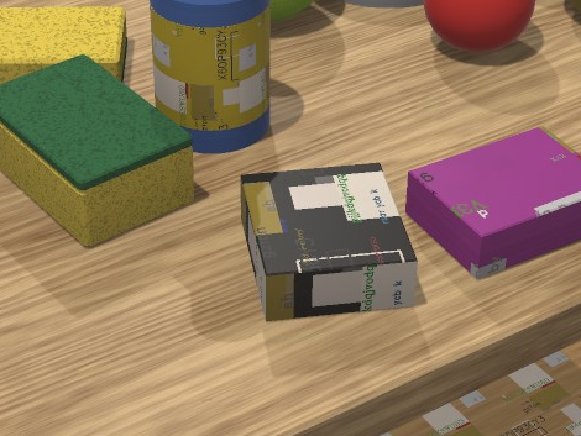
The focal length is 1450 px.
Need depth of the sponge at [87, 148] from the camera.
71.1cm.
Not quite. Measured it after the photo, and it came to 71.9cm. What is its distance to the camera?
71.9cm.
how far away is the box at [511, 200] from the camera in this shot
71.2cm.
